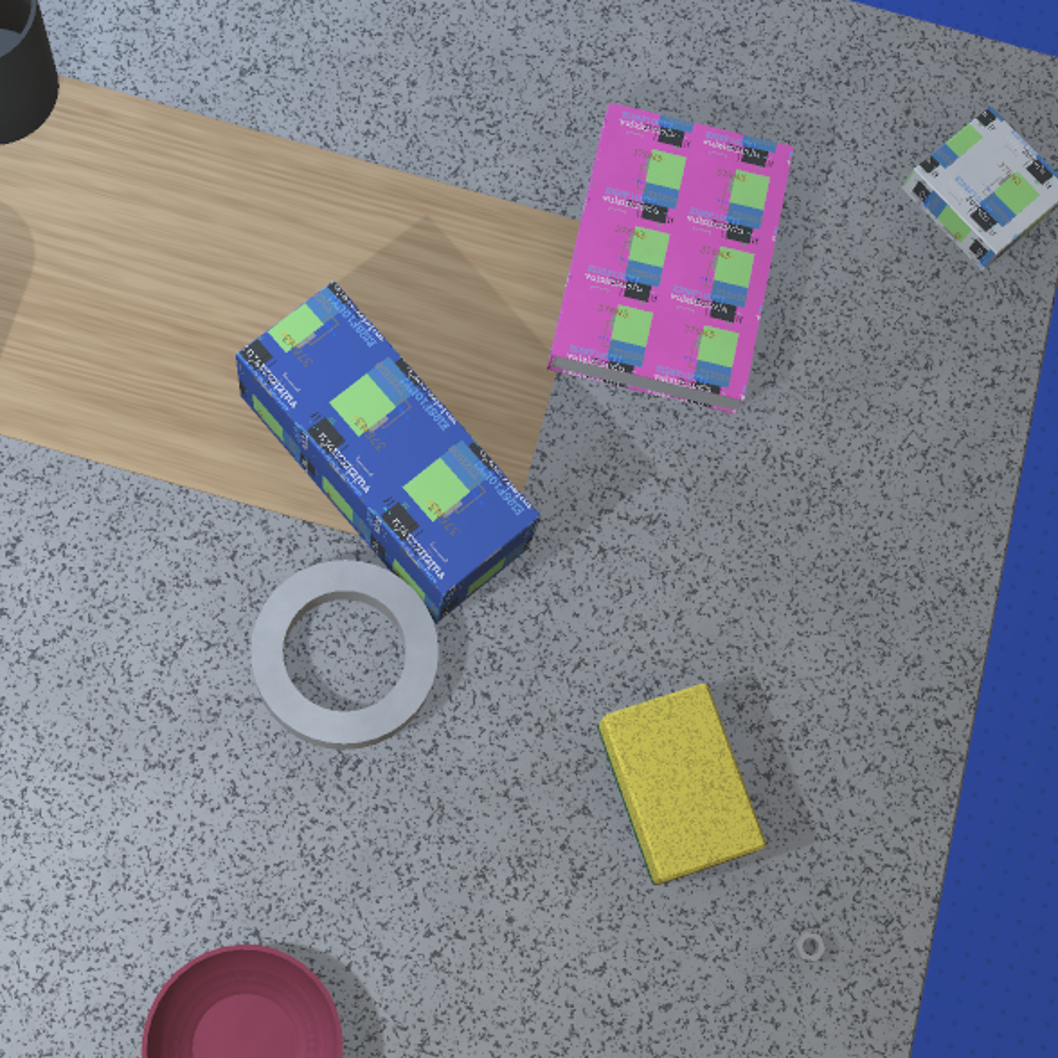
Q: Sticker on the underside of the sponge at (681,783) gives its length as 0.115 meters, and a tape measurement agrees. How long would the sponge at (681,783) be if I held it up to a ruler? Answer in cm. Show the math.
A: Actual size ≈ 11.5 cm (from the question)
Answer: 11.5 cm
